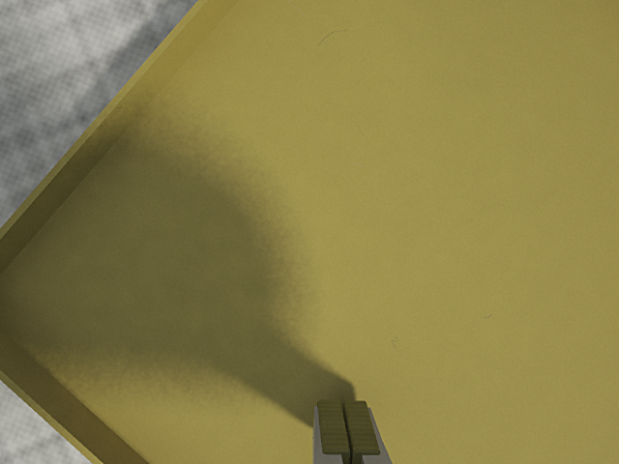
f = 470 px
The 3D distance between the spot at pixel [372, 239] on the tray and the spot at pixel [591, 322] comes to 6.9 cm.
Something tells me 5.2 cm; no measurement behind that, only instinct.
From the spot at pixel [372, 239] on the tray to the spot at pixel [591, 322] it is 6.9 cm.
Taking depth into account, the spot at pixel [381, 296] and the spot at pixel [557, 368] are 5.6 cm apart.
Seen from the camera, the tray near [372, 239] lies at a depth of 14.2 cm.
